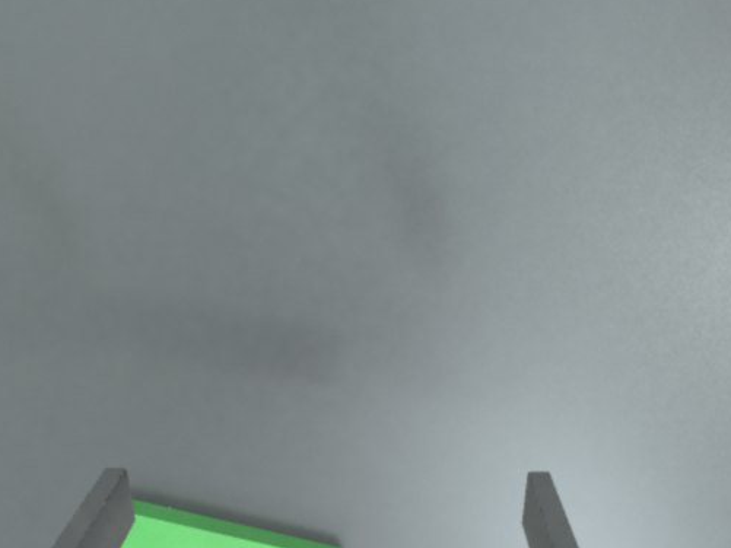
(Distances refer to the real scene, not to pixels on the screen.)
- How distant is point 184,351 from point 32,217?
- 4.5 centimeters
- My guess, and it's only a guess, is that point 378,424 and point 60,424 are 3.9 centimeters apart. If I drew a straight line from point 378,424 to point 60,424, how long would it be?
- 8 centimeters
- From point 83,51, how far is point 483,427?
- 12.4 centimeters
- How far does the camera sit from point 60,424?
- 15.7 centimeters
